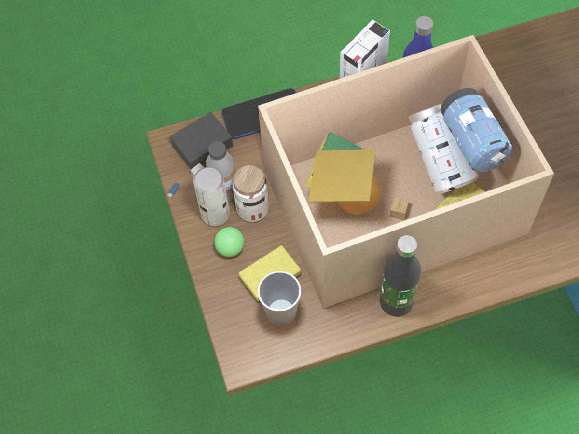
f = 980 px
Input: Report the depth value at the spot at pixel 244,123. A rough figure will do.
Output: approx. 1.9 metres
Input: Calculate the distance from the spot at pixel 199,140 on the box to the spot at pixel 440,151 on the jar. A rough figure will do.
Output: approx. 0.5 metres
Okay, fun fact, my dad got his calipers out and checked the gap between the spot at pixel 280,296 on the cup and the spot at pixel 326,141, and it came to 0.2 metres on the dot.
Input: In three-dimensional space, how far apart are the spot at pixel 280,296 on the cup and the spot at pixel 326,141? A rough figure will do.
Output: 0.2 metres
